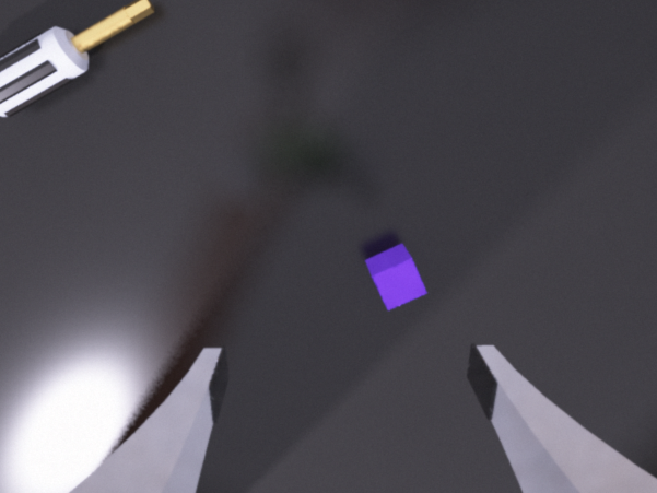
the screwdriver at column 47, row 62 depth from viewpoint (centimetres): 18.3
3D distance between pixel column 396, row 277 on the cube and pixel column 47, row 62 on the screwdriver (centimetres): 17.7
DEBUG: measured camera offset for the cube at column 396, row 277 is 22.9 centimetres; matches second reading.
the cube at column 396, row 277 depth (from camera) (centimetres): 22.9
